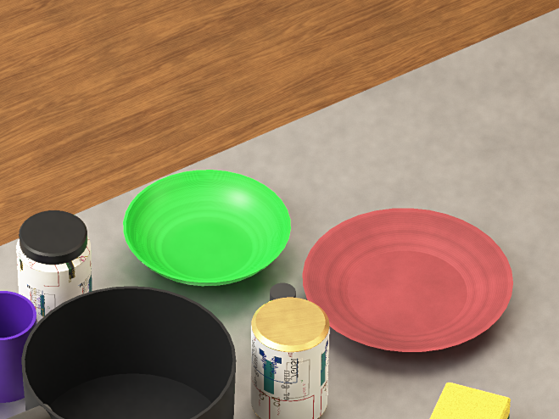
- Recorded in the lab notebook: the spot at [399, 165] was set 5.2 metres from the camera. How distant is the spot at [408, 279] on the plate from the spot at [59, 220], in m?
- 0.5 metres.
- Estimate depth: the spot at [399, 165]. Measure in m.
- 5.2 metres.
